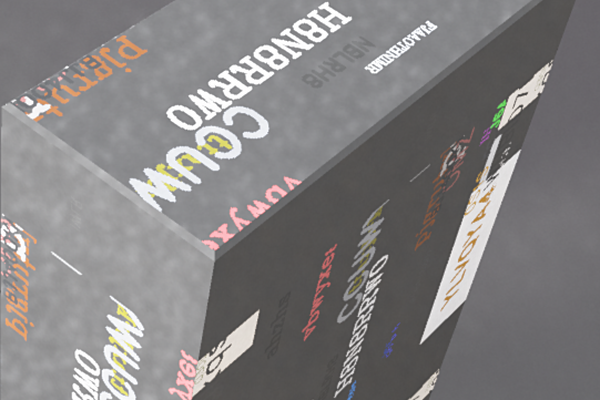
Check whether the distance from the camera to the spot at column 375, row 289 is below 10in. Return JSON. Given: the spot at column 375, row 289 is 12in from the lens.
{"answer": false}
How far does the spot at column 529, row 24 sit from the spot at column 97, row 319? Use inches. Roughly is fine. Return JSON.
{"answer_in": 4}
